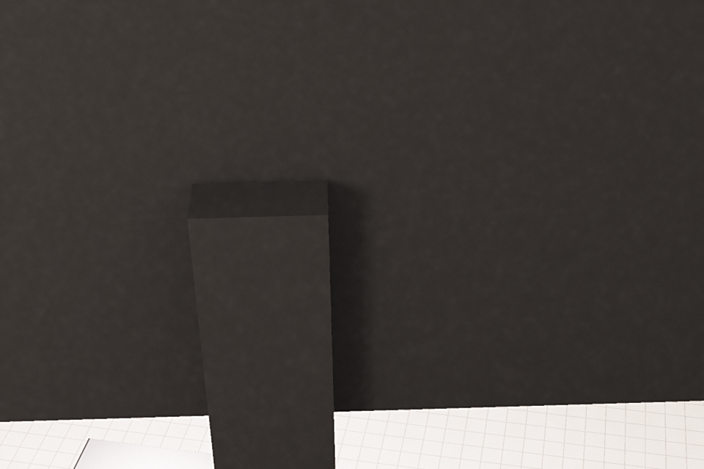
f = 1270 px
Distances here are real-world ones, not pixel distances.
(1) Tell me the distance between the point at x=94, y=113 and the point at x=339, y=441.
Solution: 144.8 centimetres
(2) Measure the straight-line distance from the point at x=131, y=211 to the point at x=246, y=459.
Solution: 12.9 centimetres
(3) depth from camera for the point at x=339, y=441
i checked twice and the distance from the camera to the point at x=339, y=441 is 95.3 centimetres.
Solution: 95.3 centimetres
